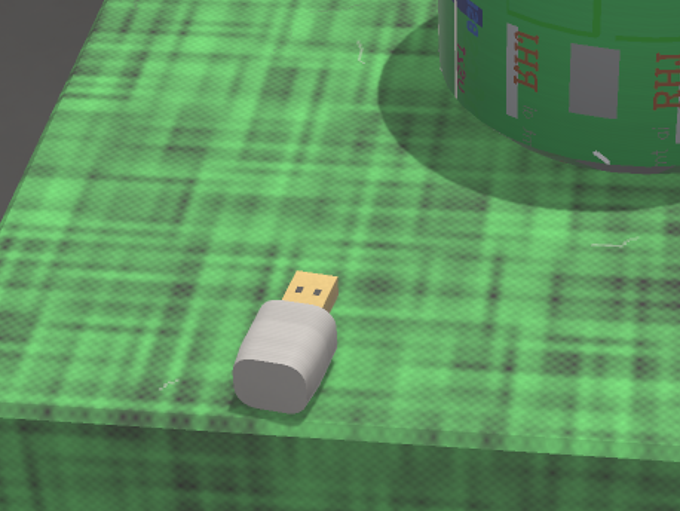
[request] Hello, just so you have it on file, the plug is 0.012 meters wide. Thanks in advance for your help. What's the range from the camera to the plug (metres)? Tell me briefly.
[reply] Measured from the camera, the plug is 0.277 meters away.
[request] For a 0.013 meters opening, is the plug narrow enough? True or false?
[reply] True
